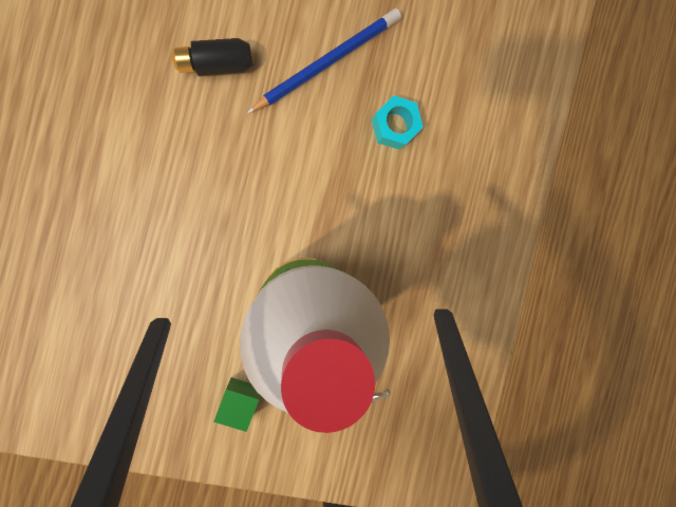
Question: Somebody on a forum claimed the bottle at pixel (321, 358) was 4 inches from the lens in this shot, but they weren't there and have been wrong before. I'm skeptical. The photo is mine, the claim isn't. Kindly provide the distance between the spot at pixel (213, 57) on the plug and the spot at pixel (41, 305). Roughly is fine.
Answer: The direct distance between the spot at pixel (213, 57) on the plug and the spot at pixel (41, 305) works out to 8 inches.

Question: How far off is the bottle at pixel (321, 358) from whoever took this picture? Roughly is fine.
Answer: The distance between the lens and the bottle at pixel (321, 358) is 5 inches.

